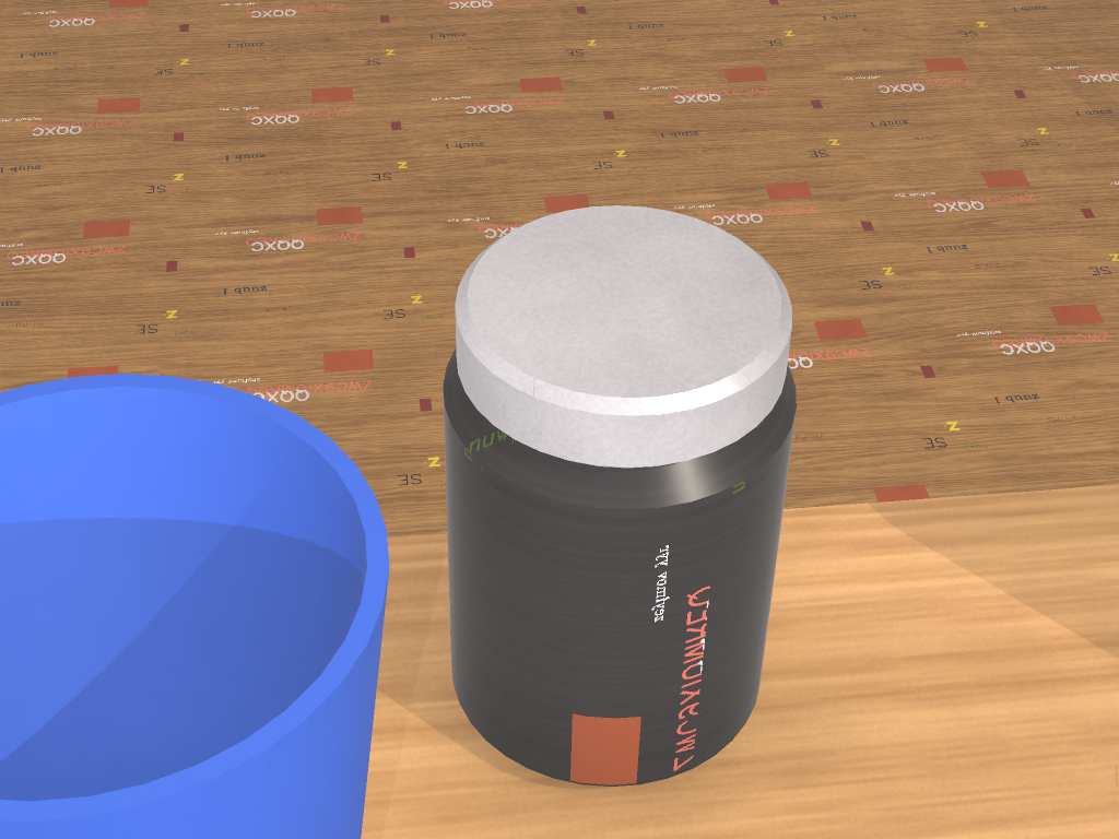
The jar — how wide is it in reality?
5.9cm
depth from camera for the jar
30.9cm
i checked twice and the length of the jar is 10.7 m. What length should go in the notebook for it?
I think there's been a mix-up: it looks like 10.7cm, not 10.7 m.
